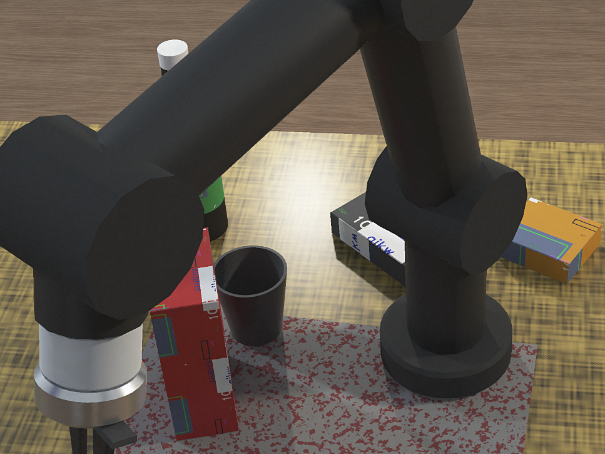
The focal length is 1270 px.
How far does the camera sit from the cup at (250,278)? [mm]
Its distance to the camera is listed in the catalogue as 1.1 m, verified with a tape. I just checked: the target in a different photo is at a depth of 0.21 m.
1100 mm.

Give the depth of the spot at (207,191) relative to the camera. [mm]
1161 mm.

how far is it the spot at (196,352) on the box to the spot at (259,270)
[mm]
158 mm.

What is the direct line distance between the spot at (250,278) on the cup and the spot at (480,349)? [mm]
210 mm.

